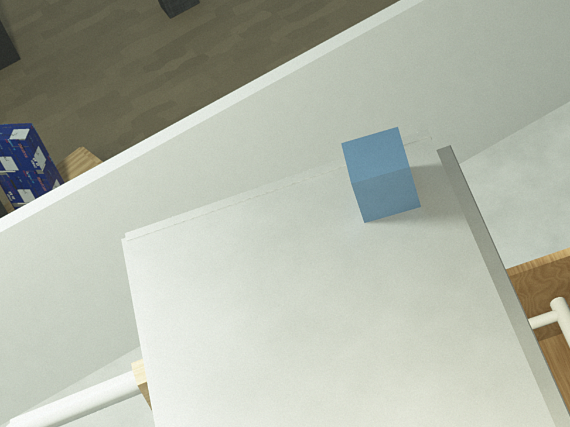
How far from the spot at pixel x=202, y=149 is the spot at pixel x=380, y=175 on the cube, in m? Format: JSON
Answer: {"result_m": 0.744}
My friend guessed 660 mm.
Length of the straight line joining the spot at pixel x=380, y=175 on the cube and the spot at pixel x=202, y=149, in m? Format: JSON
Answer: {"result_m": 0.744}
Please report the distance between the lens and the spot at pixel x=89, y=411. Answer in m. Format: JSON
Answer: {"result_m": 1.269}
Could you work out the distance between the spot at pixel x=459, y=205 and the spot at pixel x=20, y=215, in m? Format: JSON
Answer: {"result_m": 0.775}
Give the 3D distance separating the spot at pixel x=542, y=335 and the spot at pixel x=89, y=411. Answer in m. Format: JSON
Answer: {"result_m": 0.402}
